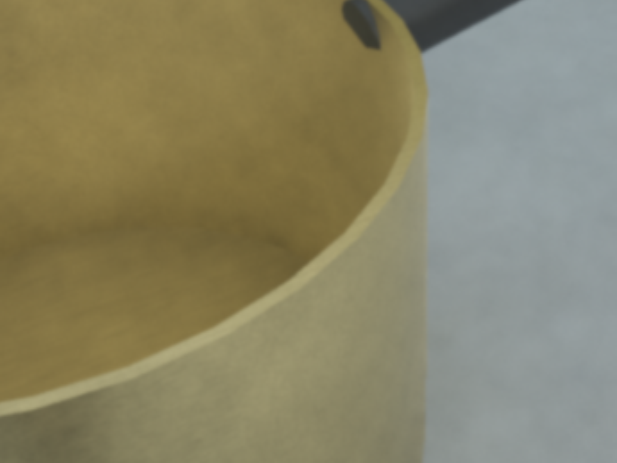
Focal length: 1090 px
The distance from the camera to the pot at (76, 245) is 39.3 cm.
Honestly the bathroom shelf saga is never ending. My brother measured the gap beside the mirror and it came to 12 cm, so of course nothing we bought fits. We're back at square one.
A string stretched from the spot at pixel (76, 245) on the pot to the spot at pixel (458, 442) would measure 15.9 cm.
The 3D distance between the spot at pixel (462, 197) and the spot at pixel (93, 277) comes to 13.6 cm.
